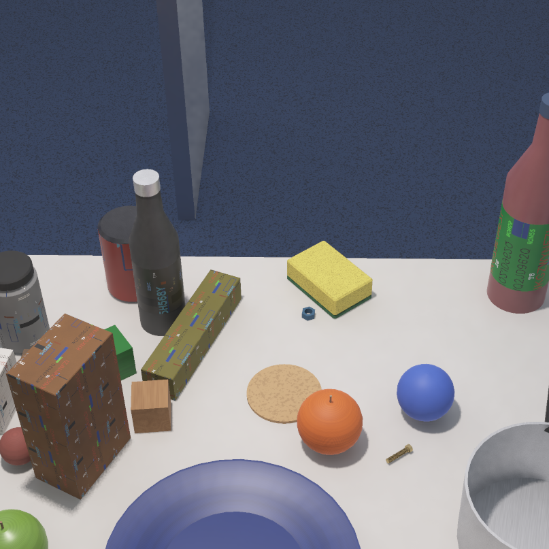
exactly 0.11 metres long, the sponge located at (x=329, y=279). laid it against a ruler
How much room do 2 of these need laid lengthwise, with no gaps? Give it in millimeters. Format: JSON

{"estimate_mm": 220}

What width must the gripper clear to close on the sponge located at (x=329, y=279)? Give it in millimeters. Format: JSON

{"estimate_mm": 74}

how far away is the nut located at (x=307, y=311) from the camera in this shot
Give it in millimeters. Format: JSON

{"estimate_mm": 1384}

